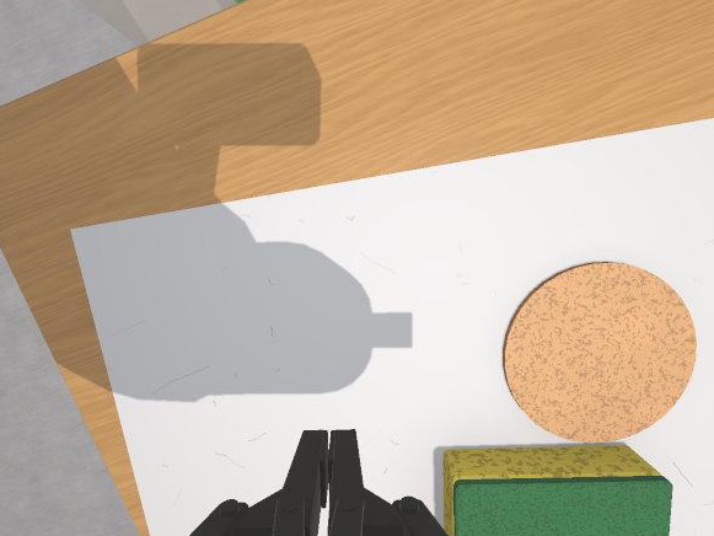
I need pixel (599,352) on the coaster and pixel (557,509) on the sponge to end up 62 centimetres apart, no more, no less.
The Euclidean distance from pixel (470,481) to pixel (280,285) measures 14 centimetres.
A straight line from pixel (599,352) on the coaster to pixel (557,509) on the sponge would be 8.3 centimetres long.
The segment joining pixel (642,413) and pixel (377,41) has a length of 24.3 centimetres.
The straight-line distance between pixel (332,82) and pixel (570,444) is 23.8 centimetres.
